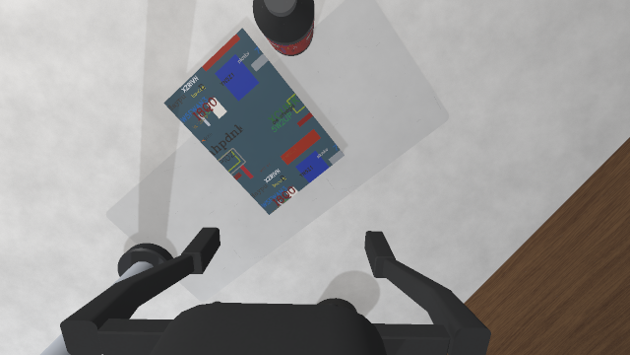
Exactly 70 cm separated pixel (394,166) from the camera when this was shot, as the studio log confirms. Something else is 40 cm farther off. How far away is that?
110 cm
